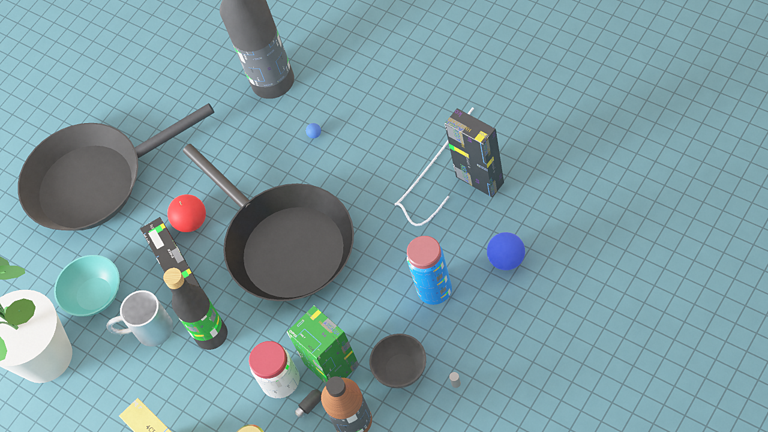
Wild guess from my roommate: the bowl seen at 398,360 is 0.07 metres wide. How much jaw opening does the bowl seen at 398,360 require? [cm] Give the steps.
Depth ≈ 218.0 cm
Edge pixels: (369, 360), (426, 360)
Apparent size = 426 − 369 = 57 px
Focal length ≈ 1280 px
Real size = depth × apparent size ÷ focal length = 218.0 × 57 ÷ 1280 = 9.7 cm
